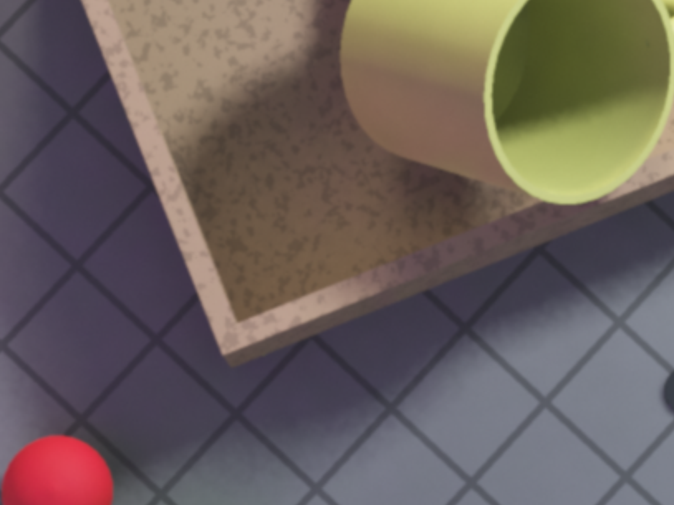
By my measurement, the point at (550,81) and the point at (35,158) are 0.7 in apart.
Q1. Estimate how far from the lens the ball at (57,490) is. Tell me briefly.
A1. Close to 4.8 feet.

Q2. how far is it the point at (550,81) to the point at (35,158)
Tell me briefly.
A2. It looks closer to 0.7 feet, so I'd double-check that 0.7 in.

